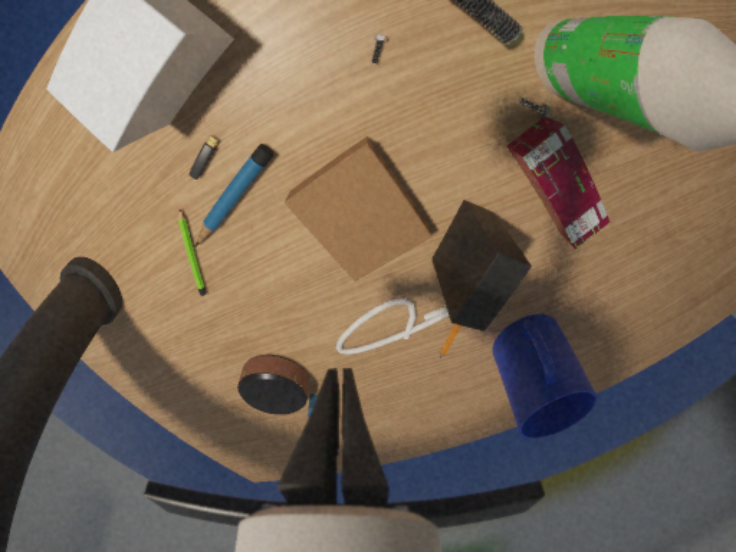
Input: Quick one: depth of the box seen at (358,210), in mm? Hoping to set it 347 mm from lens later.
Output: about 248 mm
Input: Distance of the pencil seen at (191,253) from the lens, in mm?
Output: about 287 mm
